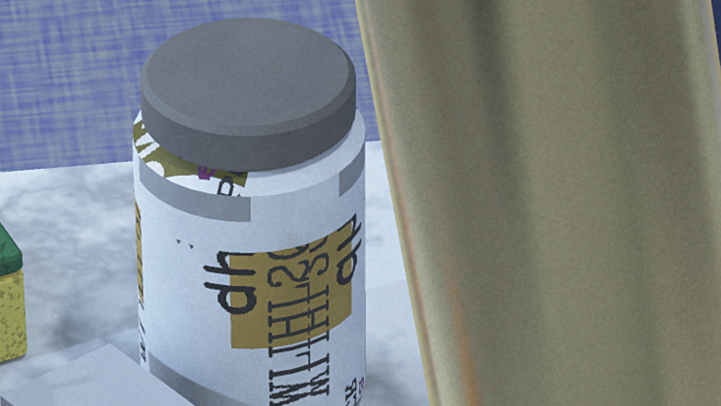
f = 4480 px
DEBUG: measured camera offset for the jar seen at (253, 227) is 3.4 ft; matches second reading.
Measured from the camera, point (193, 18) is 7.6 ft away.
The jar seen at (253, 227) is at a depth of 3.4 ft.
